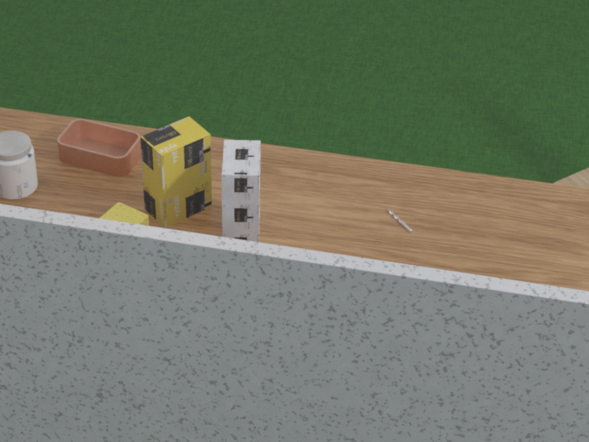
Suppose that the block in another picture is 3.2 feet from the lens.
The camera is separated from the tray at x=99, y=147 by 8.2 feet.
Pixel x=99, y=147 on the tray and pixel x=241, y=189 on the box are 1.3 feet apart.
